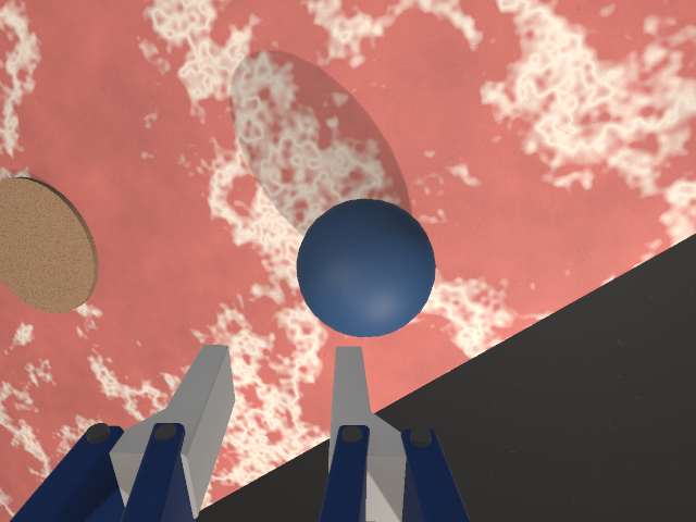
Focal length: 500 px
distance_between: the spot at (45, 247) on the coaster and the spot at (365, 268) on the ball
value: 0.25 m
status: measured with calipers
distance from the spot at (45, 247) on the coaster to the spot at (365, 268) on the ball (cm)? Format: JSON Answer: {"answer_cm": 25}
